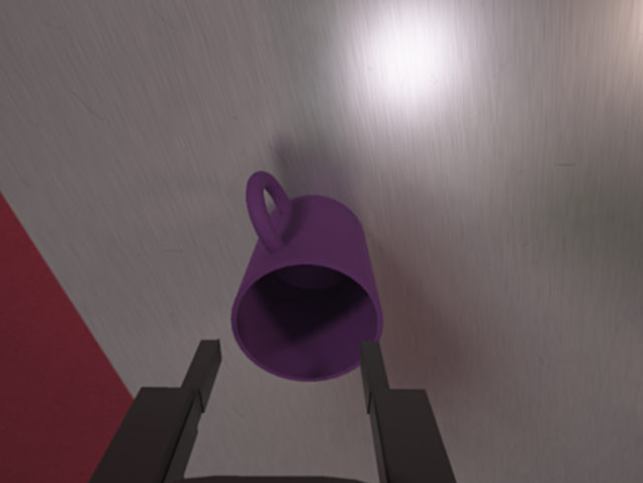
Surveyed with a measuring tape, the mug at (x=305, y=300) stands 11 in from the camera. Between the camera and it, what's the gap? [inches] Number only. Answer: 11
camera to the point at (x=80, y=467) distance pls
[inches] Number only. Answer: 58
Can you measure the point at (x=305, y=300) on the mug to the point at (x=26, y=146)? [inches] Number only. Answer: 8.7
